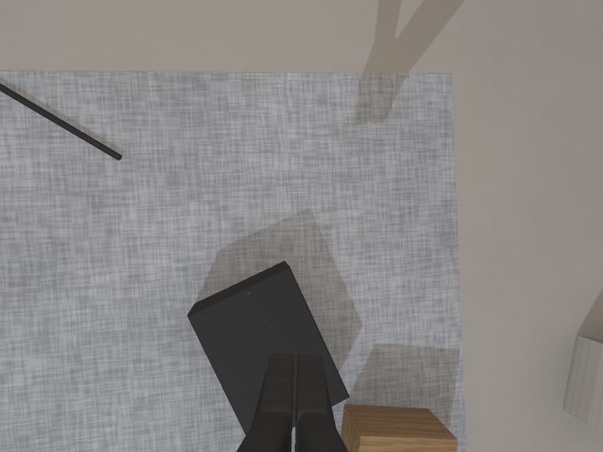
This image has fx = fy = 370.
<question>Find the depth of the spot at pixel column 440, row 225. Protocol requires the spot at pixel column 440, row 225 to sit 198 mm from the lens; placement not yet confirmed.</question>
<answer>about 226 mm</answer>
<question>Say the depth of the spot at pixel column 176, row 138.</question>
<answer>about 202 mm</answer>
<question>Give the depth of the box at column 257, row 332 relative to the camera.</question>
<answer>about 183 mm</answer>
